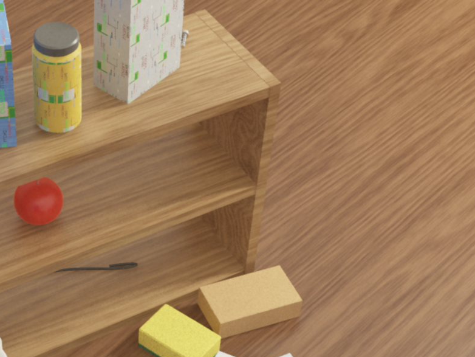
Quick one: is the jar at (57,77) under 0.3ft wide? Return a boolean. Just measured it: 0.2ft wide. True
